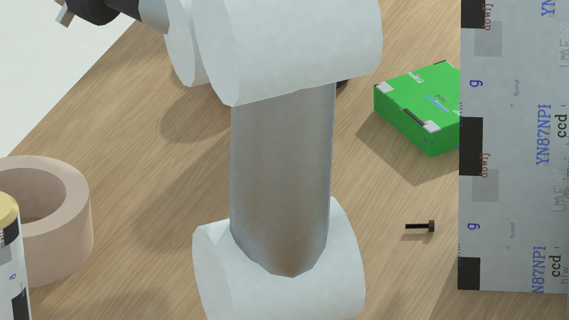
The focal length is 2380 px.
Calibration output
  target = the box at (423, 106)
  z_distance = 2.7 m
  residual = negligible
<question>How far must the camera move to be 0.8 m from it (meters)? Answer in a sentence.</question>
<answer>That would be 1.9 m.</answer>
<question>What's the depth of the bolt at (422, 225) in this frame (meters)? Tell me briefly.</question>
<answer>2.6 m.</answer>
